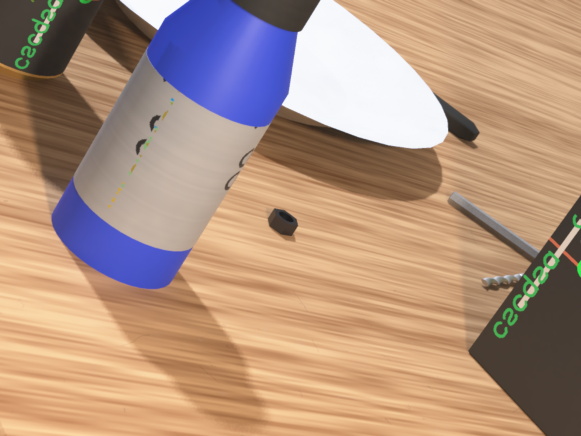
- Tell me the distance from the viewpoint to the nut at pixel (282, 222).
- 0.575 m
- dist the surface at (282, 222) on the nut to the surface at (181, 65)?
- 0.134 m
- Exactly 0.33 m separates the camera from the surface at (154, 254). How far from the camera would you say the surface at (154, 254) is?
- 0.33 m
